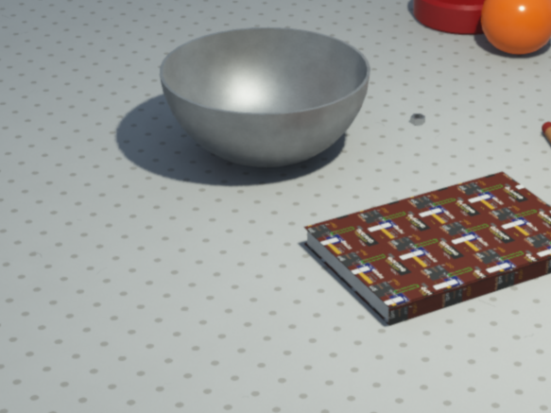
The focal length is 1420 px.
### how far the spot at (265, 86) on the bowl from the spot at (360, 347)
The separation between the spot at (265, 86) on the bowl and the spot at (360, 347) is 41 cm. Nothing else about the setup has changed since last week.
The stated value is 41 cm.

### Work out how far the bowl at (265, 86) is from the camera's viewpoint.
The camera is 140 cm from the bowl at (265, 86).

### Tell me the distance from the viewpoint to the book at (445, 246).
It's 115 cm away.

